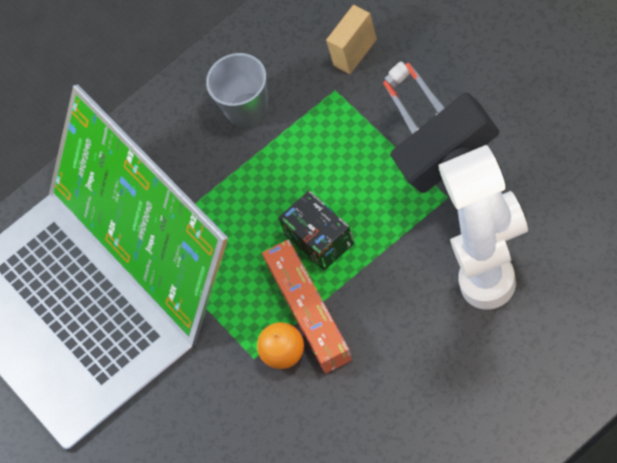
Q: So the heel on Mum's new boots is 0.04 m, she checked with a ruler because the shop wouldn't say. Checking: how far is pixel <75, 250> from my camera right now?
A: about 3.4 m
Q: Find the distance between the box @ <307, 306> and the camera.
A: about 3.26 m
